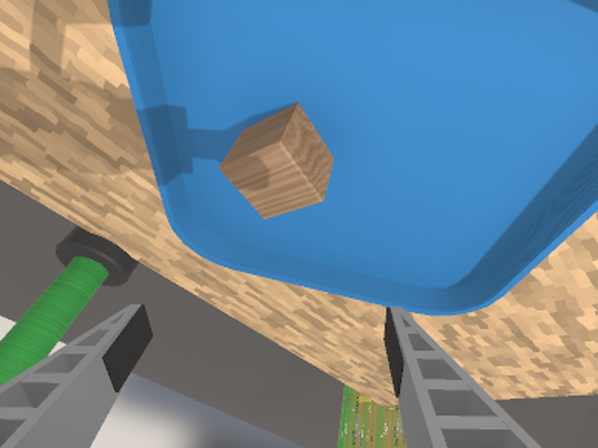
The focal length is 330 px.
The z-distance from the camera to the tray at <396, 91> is 192 mm.
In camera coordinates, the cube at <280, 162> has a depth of 190 mm.
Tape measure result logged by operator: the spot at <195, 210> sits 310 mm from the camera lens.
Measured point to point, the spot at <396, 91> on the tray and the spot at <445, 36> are 37 mm apart.
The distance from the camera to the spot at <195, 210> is 310 mm.
